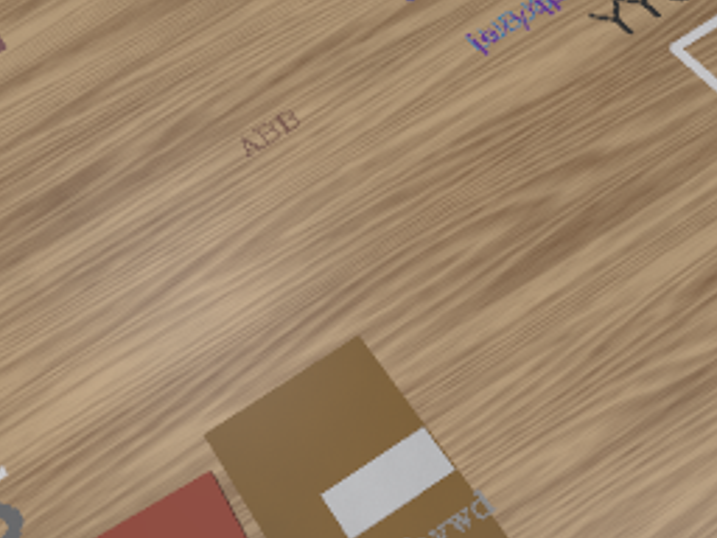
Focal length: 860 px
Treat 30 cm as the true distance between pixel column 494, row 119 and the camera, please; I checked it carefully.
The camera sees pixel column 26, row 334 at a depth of 27.5 cm.
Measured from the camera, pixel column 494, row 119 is 30 cm away.
